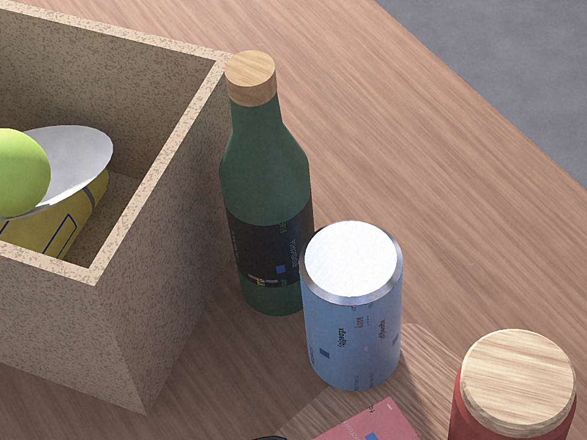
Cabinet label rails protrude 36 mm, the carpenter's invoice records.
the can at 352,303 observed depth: 632 mm
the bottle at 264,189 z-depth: 652 mm
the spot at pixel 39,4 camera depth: 1001 mm
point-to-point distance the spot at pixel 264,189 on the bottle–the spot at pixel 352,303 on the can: 92 mm
